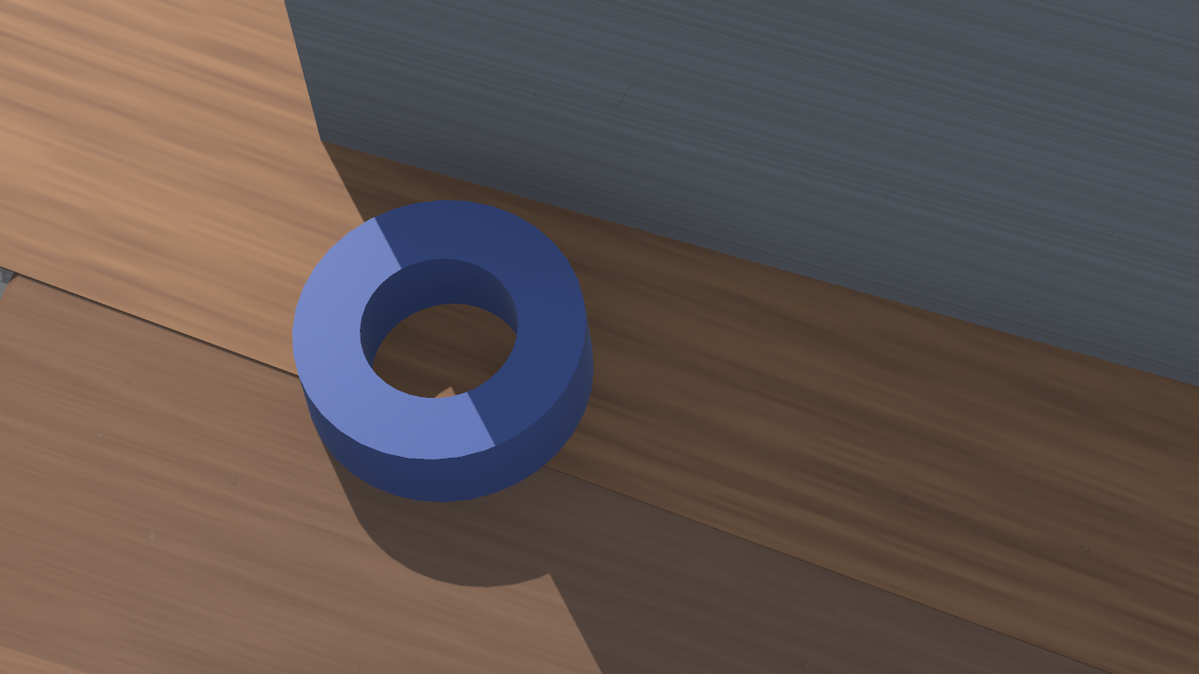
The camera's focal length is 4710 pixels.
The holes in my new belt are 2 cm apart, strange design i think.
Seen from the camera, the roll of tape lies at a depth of 96 cm.
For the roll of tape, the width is 5.9 cm.
